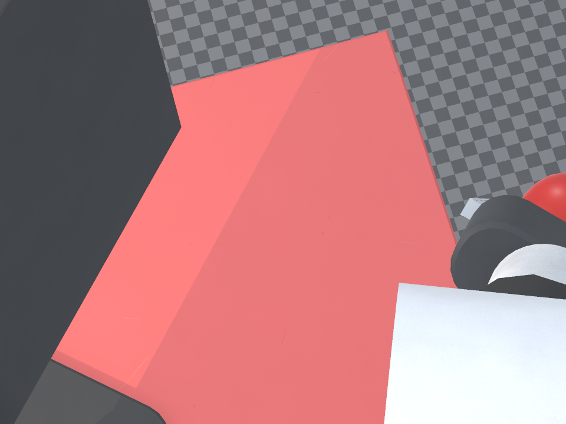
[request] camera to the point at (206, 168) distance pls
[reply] 47.3 inches.
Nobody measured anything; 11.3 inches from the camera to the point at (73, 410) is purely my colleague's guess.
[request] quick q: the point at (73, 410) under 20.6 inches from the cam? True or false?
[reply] False.
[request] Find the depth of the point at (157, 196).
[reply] 47 inches.
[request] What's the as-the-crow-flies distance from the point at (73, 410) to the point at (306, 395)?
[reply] 6.5 inches.
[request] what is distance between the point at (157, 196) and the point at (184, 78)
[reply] 36.2 inches.
